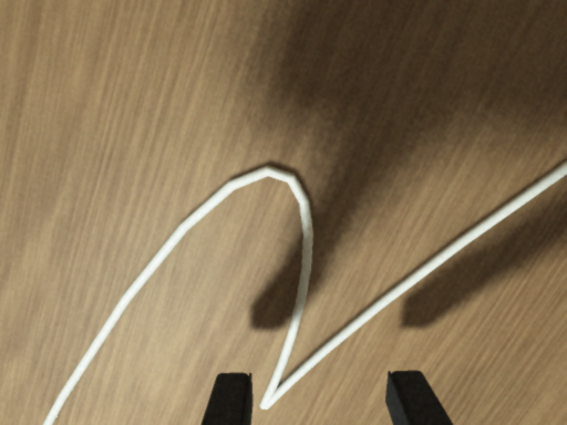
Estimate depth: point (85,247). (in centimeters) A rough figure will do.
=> 12 cm
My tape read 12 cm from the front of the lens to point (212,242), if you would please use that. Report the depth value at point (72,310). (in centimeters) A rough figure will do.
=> 13 cm
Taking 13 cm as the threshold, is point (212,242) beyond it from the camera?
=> No
